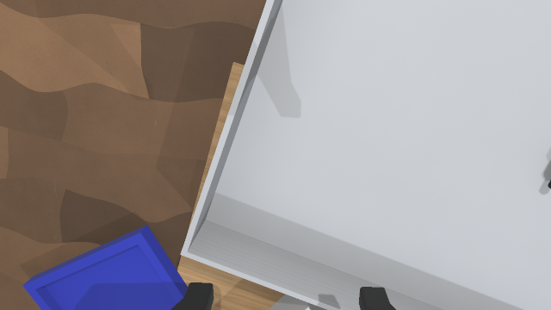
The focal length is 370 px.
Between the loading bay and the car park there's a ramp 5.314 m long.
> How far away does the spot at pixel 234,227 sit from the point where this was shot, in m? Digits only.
0.235
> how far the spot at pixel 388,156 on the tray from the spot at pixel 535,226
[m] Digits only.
0.096
